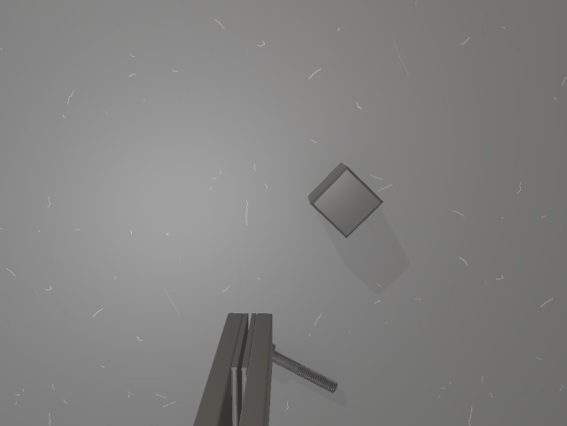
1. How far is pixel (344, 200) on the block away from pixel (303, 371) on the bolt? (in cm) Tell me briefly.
Between pixel (344, 200) on the block and pixel (303, 371) on the bolt, the distance is 9.5 cm.
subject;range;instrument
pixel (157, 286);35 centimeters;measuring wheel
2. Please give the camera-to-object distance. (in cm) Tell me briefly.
The z-distance from the camera to pixel (157, 286) is 35 cm.
